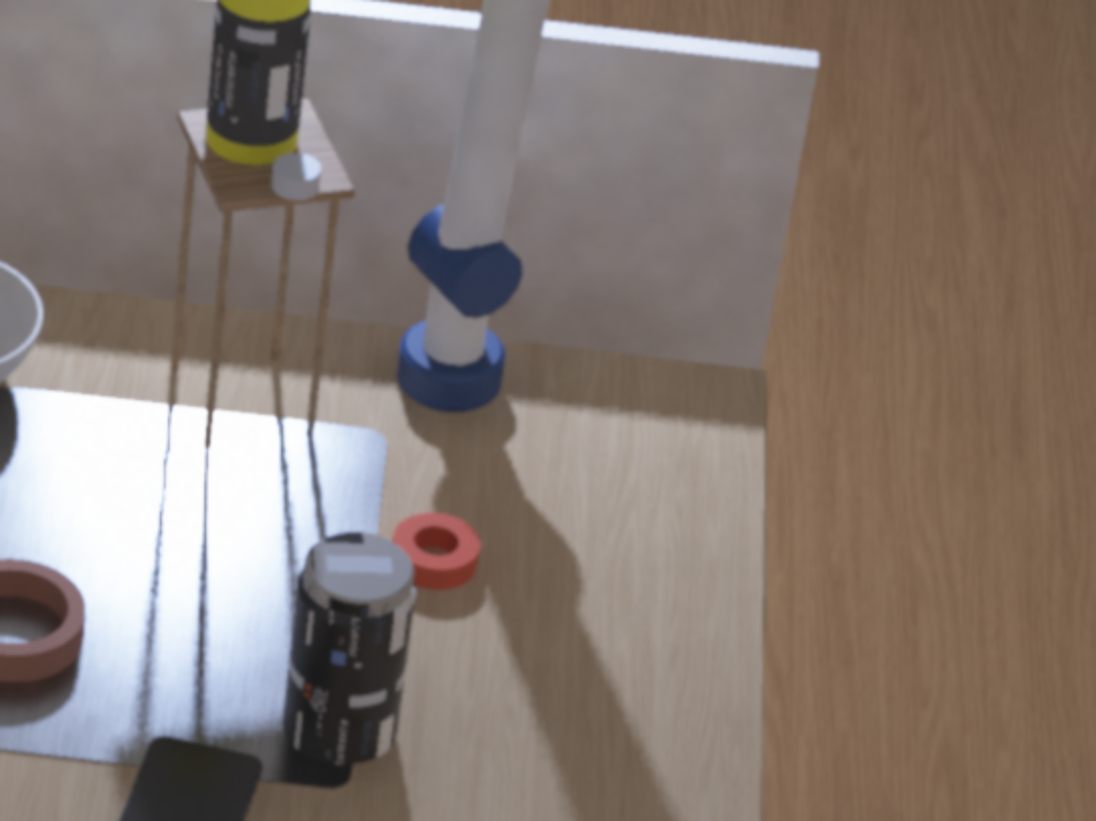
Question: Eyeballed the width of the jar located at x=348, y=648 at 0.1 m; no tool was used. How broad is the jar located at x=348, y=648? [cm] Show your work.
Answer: Depth ≈ 293.4 cm
Endpoints: (292, 641), (408, 655)
Apparent size = √((408 − 292)² + (655 − 641)²) = 117 px
Focal length ≈ 4510 px
Actual size = depth × apparent size / focal length = 293.4 × 117 / 4510 = 7.6 cm
